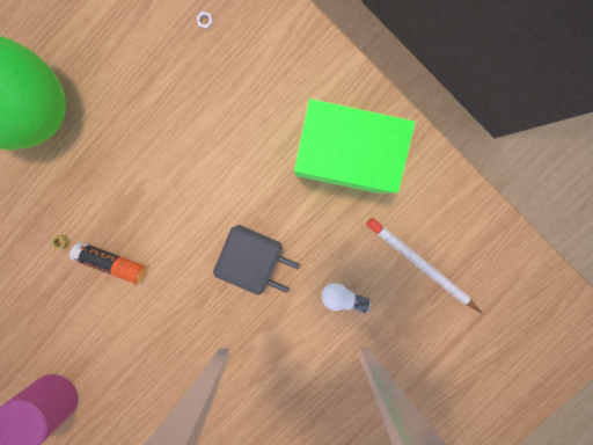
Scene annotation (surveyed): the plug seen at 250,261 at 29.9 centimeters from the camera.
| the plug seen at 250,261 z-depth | 29.9 centimeters |
